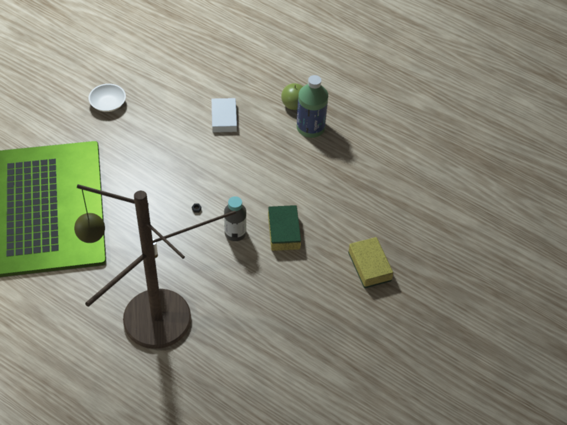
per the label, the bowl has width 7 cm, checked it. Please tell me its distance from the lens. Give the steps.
Actual span = 7.0 cm, as given
Endpoints: (88, 97), (125, 97)
Apparent span = 125 − 88 = 37 px
Focal length ≈ 960 px
Depth = focal length × actual span ÷ apparent span = 960 × 7.0 ÷ 37 = 181.6 cm
